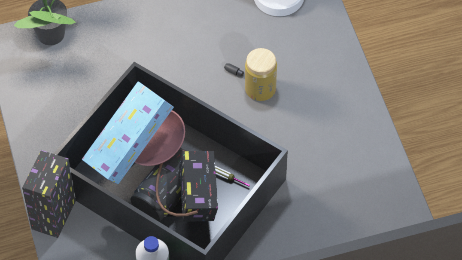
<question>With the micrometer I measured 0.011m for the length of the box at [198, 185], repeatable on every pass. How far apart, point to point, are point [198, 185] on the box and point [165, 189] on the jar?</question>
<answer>I get 0.1m.</answer>
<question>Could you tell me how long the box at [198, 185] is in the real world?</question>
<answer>It looks closer to 0.14m, so I'd double-check that 0.011m.</answer>
